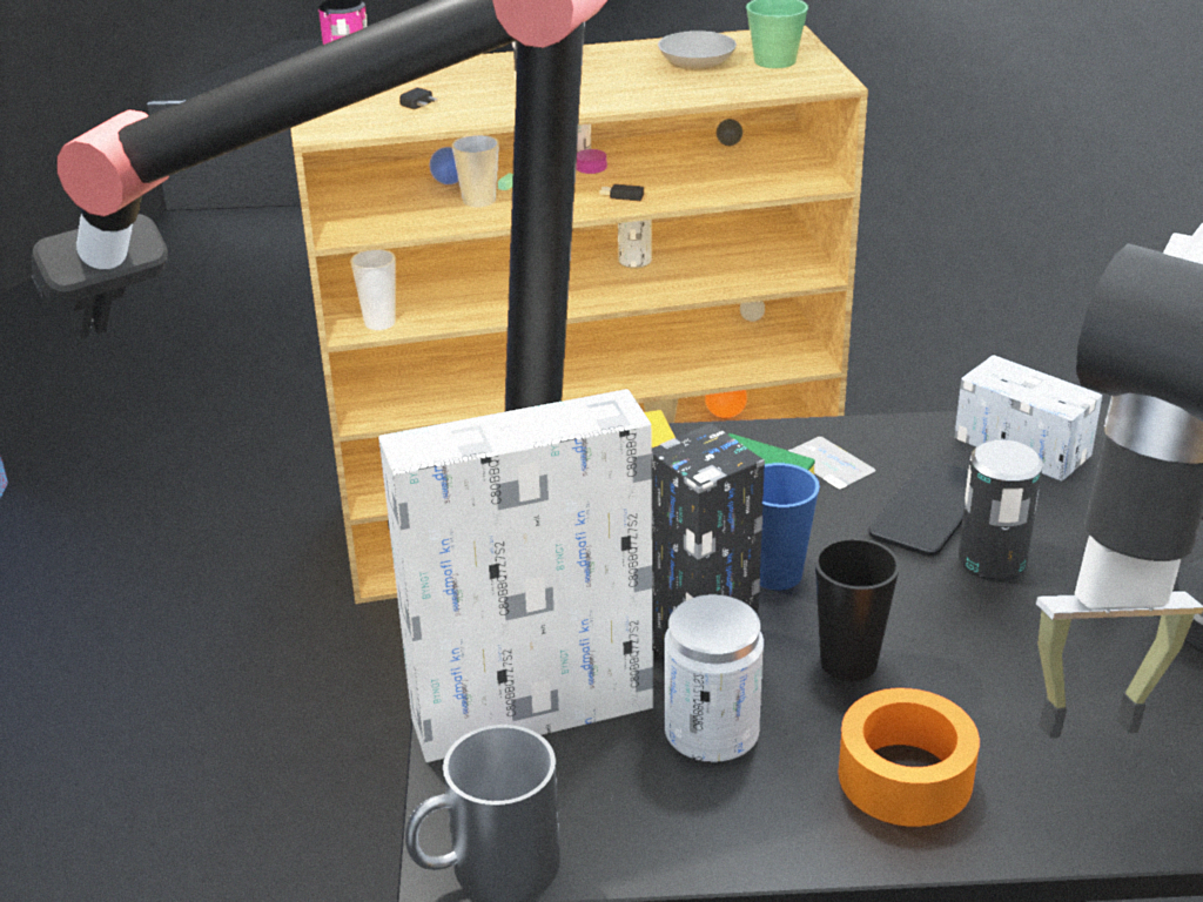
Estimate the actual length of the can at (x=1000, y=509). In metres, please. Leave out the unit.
0.13
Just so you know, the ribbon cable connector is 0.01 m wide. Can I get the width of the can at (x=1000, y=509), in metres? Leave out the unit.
0.06
